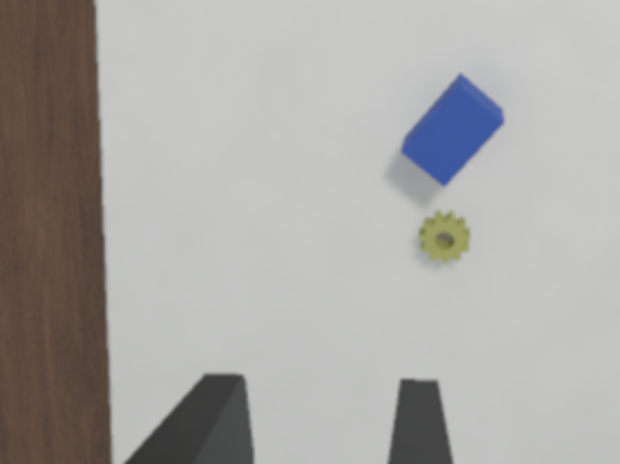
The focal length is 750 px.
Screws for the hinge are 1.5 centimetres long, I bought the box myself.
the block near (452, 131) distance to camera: 32 centimetres
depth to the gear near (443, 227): 36 centimetres
